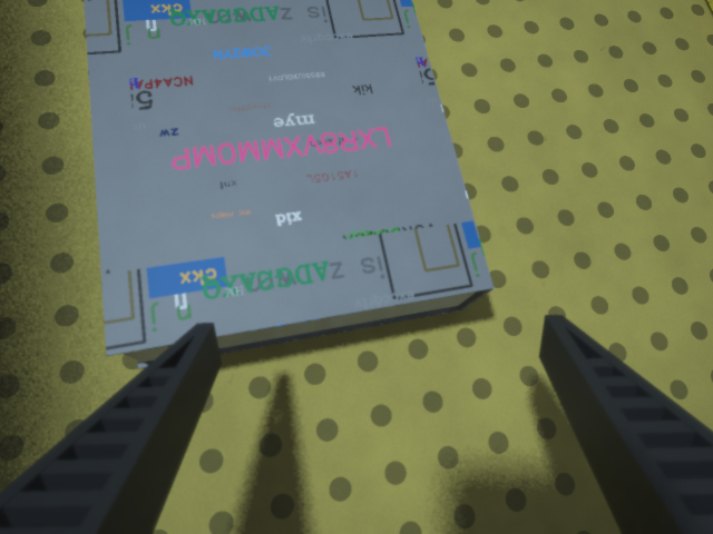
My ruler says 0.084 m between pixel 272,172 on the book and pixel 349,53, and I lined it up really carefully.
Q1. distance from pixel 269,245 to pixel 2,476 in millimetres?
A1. roughly 163 mm

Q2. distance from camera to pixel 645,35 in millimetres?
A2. roughly 374 mm

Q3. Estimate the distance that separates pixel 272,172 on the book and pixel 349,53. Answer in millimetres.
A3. 84 mm

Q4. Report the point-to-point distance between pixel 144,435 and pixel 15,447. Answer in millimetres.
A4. roughly 156 mm

